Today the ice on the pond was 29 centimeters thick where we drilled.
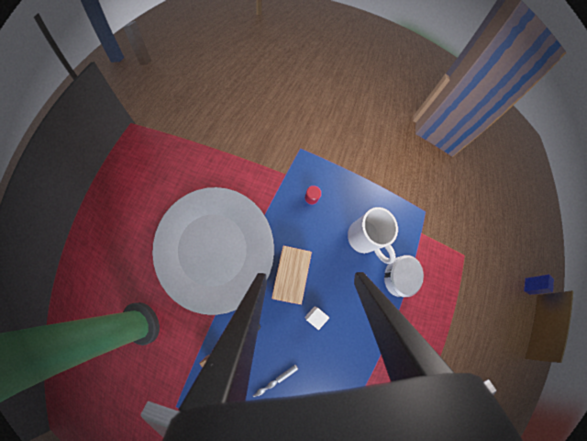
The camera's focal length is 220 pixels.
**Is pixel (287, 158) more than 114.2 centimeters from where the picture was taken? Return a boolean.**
true

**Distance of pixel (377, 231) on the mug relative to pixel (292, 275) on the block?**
20.6 centimeters

